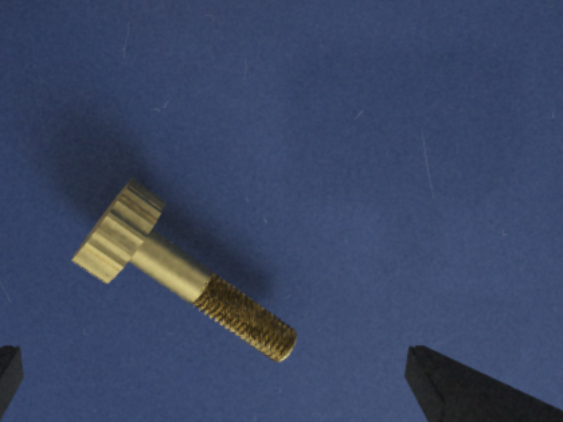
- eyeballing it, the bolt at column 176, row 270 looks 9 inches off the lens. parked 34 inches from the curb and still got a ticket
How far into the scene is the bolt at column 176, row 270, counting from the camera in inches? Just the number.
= 7.9
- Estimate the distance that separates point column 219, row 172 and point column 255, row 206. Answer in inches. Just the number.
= 0.8
